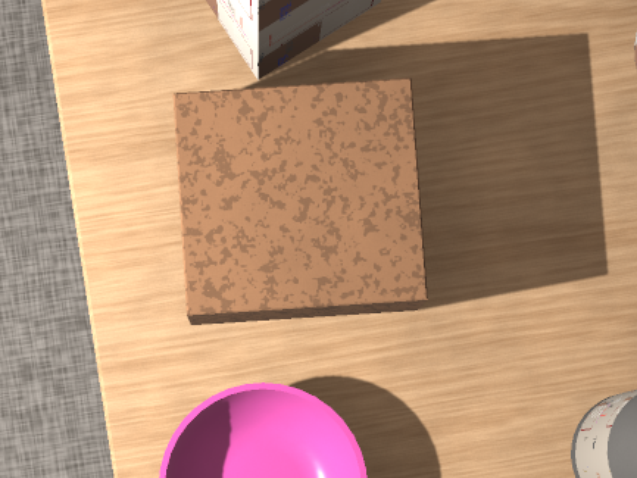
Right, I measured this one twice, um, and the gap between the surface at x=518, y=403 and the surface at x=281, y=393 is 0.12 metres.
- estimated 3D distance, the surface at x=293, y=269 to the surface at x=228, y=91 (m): 0.09
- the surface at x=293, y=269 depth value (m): 0.98
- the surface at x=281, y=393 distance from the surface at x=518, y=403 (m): 0.12
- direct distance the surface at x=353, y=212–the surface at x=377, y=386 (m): 0.1
